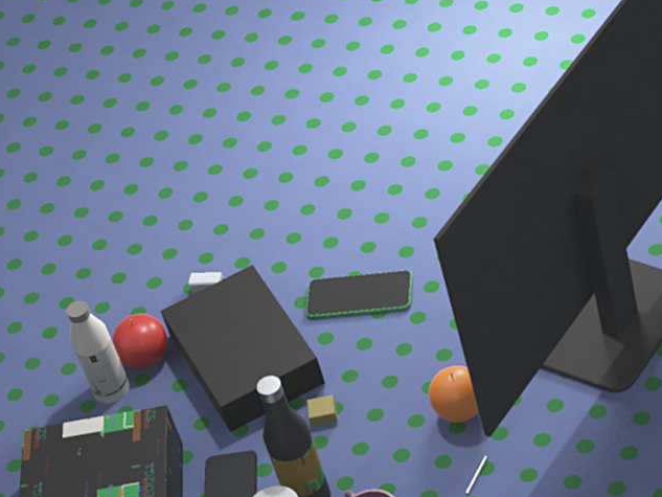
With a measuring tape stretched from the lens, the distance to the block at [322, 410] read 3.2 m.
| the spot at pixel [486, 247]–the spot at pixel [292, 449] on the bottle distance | 0.4 m |
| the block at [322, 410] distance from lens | 3.2 m |
